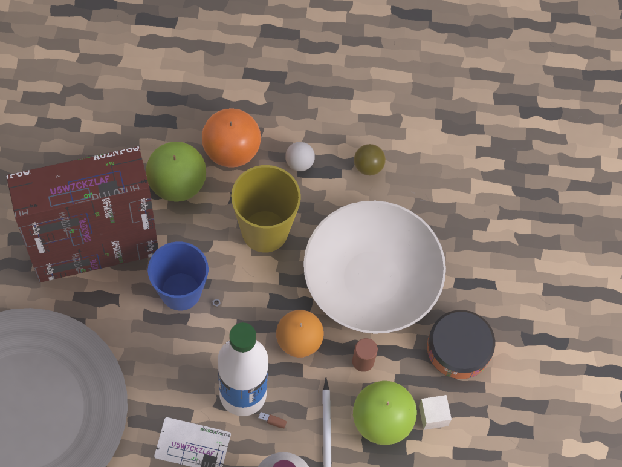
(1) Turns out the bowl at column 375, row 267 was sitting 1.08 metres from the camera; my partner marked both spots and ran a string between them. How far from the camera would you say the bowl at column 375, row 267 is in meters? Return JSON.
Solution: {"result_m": 1.08}
